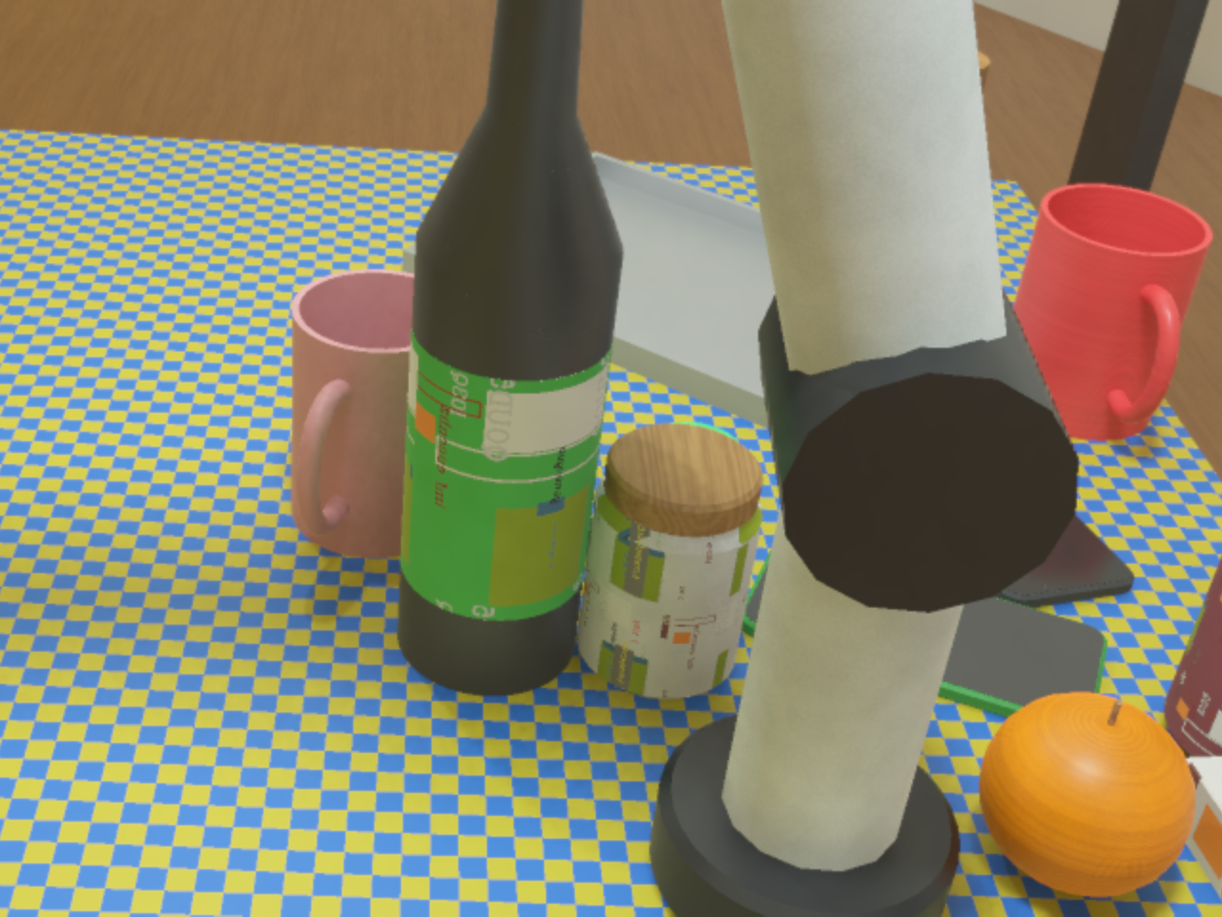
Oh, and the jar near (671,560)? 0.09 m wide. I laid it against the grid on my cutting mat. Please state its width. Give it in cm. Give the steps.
Physical span ≈ 9.0 cm (from the question)
So the width is 9.0 cm.
